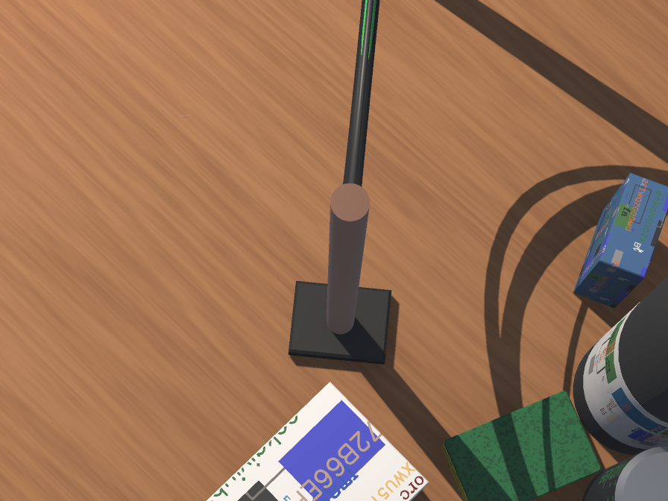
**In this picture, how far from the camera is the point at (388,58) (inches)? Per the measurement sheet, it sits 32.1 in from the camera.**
32.1 in

